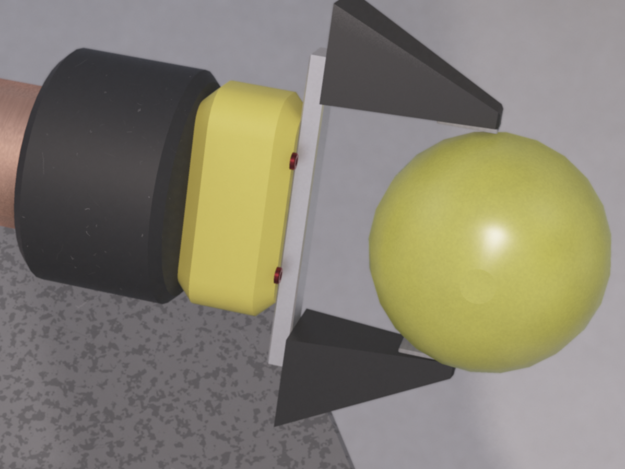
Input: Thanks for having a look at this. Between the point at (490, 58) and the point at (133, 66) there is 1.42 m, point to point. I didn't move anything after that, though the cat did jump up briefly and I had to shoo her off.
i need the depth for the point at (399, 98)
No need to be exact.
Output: 0.39 m
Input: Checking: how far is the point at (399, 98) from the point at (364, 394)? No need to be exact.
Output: 0.09 m
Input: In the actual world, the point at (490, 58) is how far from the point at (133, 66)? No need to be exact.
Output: 1.42 m
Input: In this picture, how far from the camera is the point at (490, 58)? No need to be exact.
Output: 1.79 m
